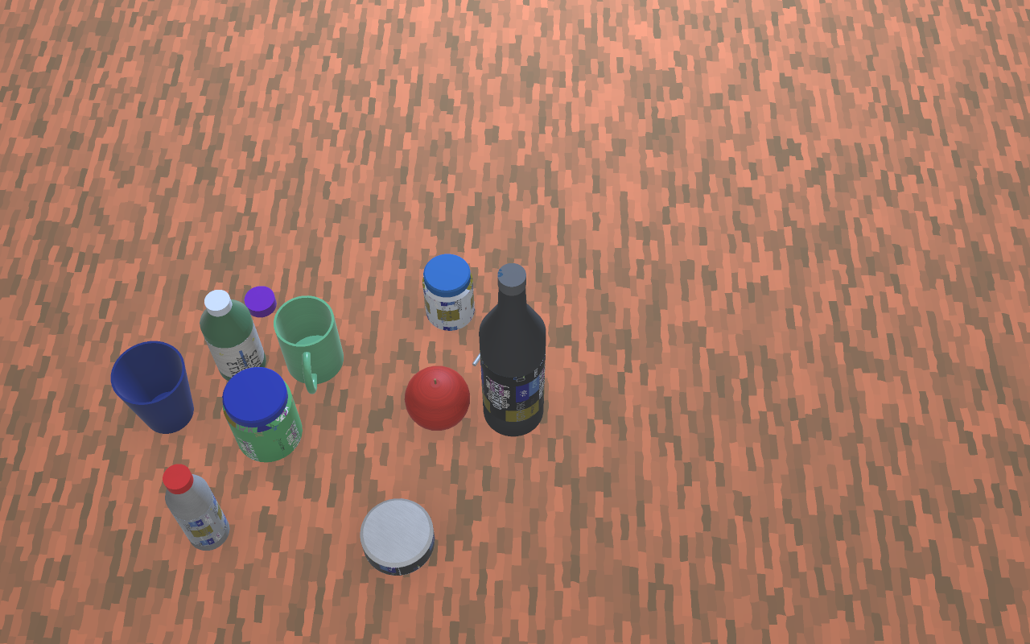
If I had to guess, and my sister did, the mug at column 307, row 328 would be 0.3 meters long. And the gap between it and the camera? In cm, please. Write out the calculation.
Physical size ≈ 11.4 cm
Endpoints: (295, 297), (324, 382)
Size in the image = √((324 − 295)² + (382 − 297)²) = 90 px
Focal length ≈ 1180 px
Depth = focal length × physical size ÷ size in the image = 1180 × 11.4 ÷ 90 = 149.5 cm
